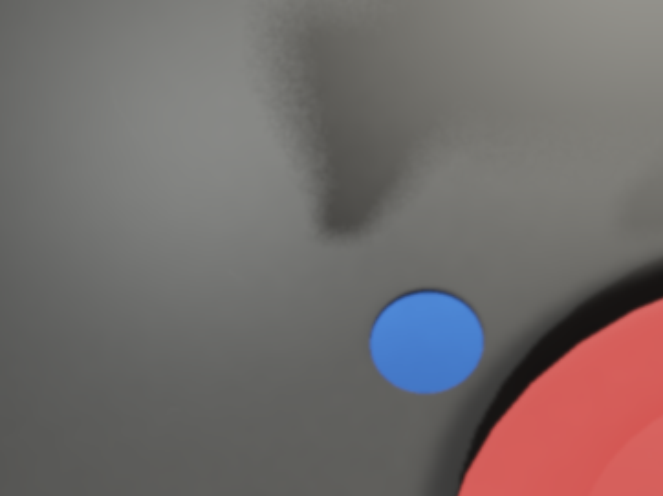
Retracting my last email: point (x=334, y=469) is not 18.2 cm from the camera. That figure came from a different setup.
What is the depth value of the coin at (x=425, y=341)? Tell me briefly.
22.6 cm, roughly.

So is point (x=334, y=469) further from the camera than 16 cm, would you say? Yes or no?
yes

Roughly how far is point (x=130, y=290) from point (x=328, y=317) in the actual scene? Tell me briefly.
Around 4.5 cm, point to point.

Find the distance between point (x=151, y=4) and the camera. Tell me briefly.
It's 20.1 cm away.

